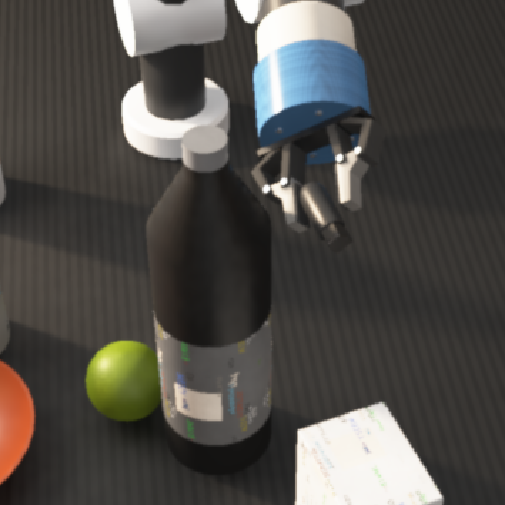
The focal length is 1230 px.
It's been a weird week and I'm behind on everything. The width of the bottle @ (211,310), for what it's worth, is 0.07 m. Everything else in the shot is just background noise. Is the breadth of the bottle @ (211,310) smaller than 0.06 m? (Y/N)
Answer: N
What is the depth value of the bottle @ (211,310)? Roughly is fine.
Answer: 0.72 m
